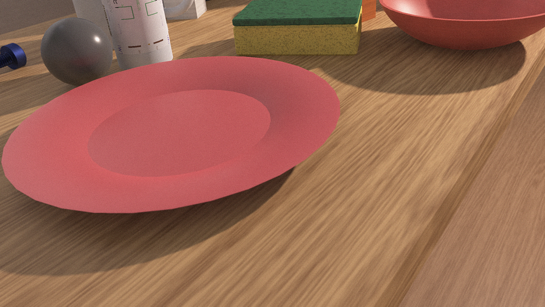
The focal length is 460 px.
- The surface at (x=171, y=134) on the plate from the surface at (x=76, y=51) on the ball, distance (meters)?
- 0.124 metres
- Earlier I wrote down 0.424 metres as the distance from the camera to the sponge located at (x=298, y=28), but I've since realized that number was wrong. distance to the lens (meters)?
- 0.386 metres
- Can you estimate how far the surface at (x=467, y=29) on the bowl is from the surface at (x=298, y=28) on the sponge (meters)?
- 0.132 metres
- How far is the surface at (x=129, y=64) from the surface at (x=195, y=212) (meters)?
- 0.225 metres
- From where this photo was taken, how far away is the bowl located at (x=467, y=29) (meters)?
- 0.337 metres
